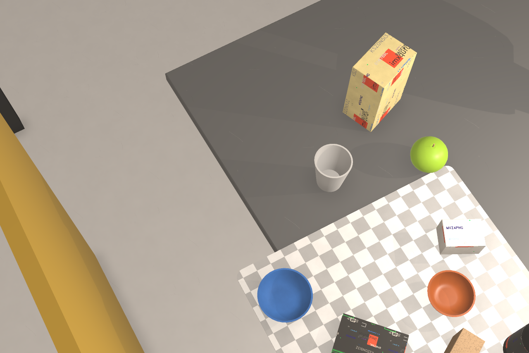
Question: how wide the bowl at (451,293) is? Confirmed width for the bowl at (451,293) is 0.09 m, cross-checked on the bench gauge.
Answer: 0.09 m wide.

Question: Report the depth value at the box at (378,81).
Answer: The depth is 1.34 m.

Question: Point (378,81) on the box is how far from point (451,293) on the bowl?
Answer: Straight line: 0.44 m.

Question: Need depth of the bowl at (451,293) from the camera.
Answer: The depth is 1.33 m.

